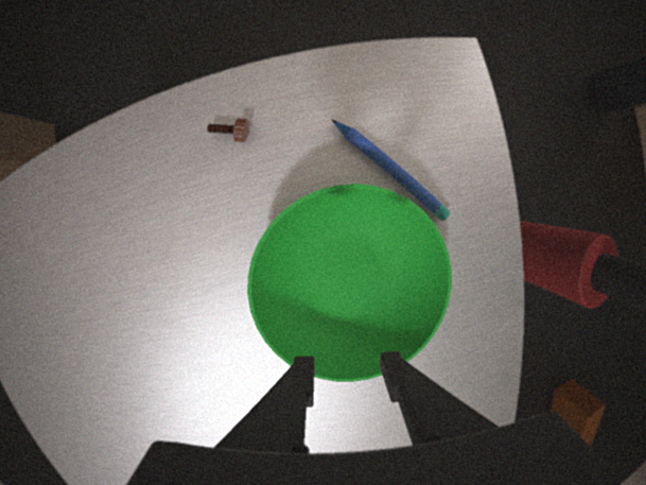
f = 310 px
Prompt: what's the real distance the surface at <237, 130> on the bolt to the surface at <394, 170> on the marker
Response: 128 millimetres

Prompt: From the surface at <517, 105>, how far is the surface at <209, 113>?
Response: 1309 millimetres

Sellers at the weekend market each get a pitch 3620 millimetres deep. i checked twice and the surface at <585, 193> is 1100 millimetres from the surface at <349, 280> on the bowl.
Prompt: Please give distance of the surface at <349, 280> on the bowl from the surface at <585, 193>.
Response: 1100 millimetres

